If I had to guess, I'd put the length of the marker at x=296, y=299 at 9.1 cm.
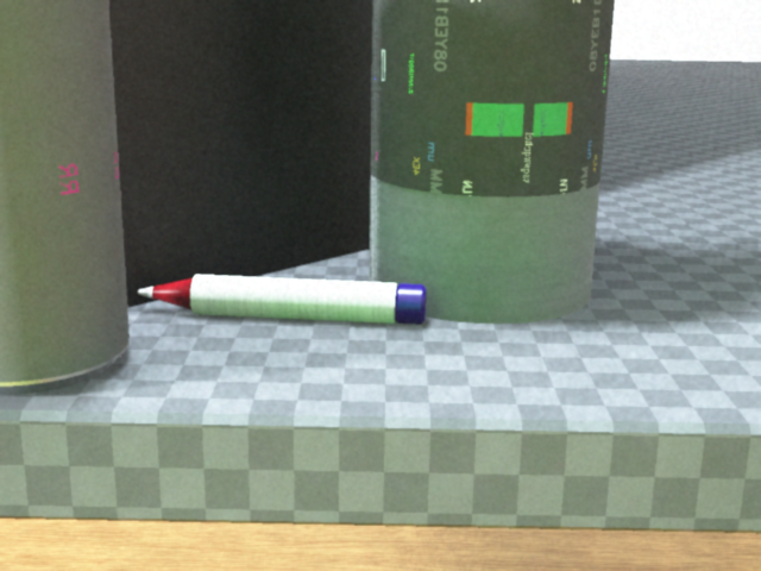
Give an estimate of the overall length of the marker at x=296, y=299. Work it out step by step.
Depth ≈ 30.5 cm
Endpoints: (139, 291), (424, 304)
Size in pixels = sqrt((424 - 139)^2 + (304 - 291)^2) = 285 px
Focal length ≈ 990 px
Actual size = depth * size in pixels / focal length = 30.5 * 285 / 990 = 8.8 cm
